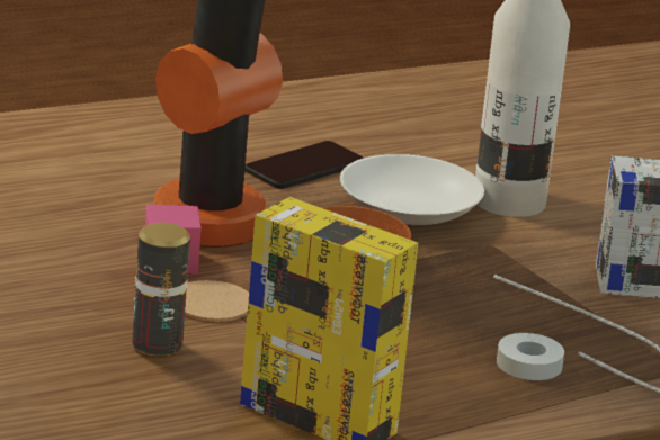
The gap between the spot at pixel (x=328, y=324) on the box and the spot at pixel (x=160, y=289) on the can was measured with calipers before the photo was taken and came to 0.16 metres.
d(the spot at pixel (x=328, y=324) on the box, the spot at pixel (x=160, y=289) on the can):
0.16 metres
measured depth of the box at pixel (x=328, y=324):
1.82 metres
